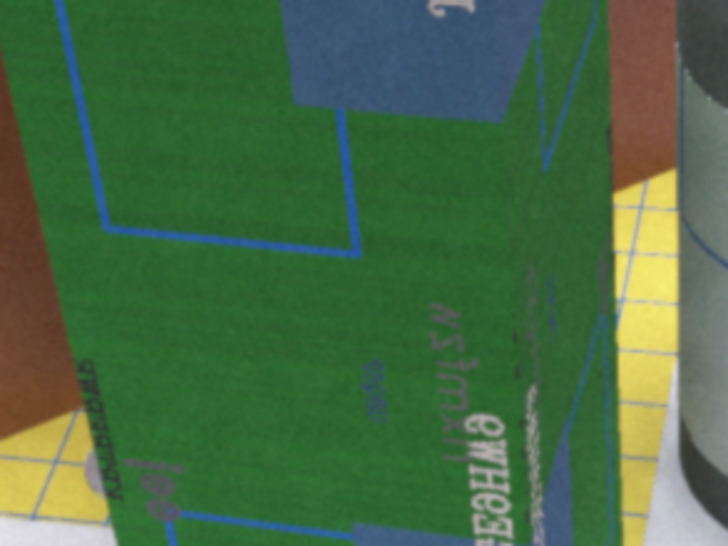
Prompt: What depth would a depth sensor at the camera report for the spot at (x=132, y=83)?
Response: 12.4 inches

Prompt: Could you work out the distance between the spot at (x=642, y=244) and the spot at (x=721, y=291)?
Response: 4 inches

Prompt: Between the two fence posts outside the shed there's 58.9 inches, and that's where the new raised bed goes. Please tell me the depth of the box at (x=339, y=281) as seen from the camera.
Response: 12.9 inches

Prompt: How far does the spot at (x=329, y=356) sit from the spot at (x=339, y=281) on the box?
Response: 0.6 inches

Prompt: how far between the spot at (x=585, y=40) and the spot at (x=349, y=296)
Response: 2.1 inches

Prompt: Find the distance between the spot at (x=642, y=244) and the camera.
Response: 21 inches

